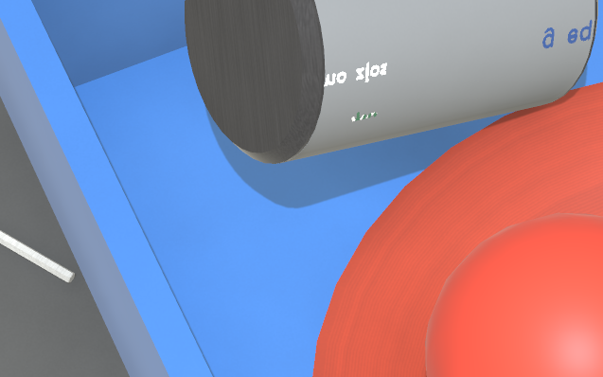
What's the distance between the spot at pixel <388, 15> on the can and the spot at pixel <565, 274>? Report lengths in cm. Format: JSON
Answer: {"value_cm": 9.7}
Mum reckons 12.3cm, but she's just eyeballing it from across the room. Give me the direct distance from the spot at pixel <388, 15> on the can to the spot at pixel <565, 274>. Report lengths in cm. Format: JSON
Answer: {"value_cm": 9.7}
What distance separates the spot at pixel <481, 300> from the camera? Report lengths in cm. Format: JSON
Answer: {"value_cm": 52.6}
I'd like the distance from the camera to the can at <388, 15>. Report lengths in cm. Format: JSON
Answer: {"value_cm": 56.7}
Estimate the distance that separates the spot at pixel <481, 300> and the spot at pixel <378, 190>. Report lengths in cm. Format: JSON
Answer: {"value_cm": 14.4}
